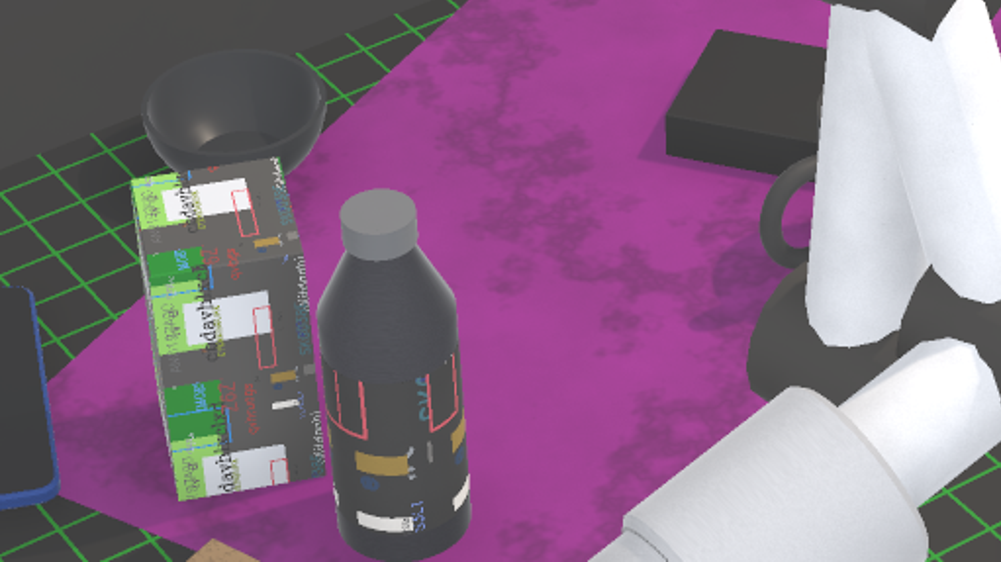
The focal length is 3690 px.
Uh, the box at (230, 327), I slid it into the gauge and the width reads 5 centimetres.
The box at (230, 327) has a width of 5 centimetres.
